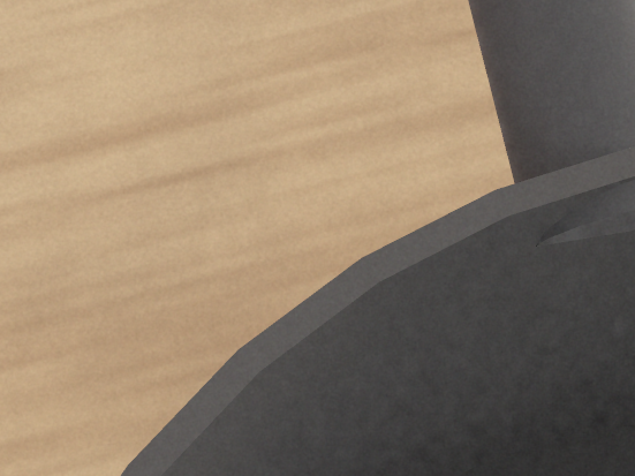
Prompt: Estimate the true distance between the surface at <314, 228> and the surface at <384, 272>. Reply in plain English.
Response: approx 104 mm

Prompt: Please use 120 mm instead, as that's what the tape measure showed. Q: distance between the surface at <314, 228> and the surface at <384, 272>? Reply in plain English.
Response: No need to estimate: it's 120 mm.

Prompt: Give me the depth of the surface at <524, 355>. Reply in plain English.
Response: Depth: 257 mm.

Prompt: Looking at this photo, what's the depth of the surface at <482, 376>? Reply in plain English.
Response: Depth: 259 mm.

